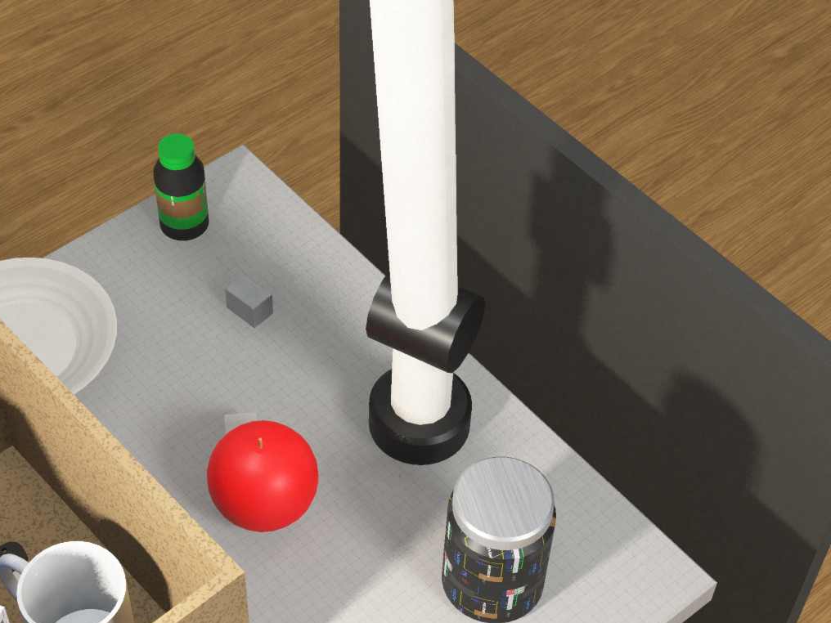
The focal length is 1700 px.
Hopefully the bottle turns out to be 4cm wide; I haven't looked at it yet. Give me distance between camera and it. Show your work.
True span ~ 4.2 cm
Endpoints: (155, 190), (205, 184)
Span in the image = sqrt((205 - 155)**2 + (190 - 184)**2) = 50 px
Depth = focal length * true span / span in the image = 1700 * 4.2 / 50 = 142.8 cm
